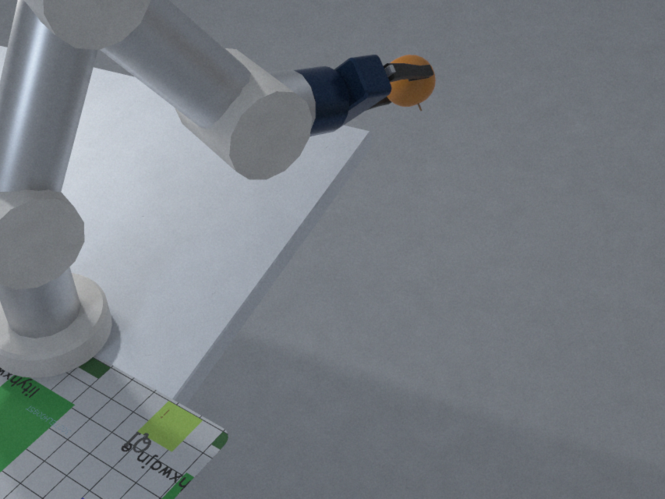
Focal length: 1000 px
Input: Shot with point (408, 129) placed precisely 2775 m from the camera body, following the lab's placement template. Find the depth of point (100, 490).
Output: ~951 millimeters
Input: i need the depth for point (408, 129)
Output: About 2775 millimeters, going by the photo. Is 2775 m a typo?
